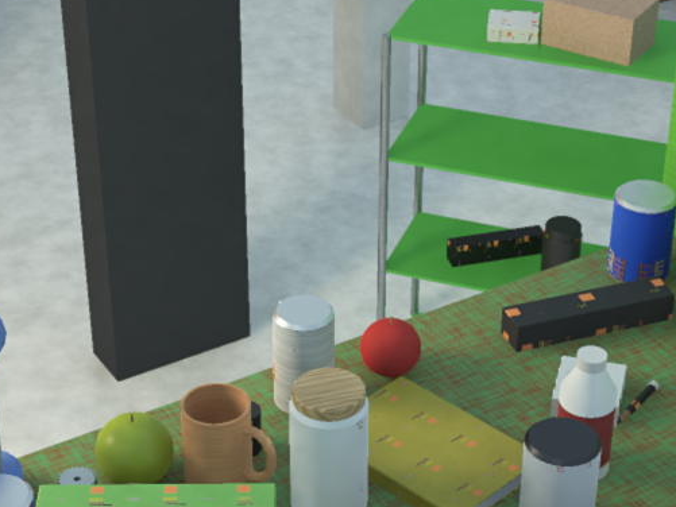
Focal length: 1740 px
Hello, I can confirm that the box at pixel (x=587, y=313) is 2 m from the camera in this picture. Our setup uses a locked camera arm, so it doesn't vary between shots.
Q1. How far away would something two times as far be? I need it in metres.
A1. 4 m

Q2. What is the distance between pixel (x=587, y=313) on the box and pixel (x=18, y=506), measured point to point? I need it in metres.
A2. 0.73 m

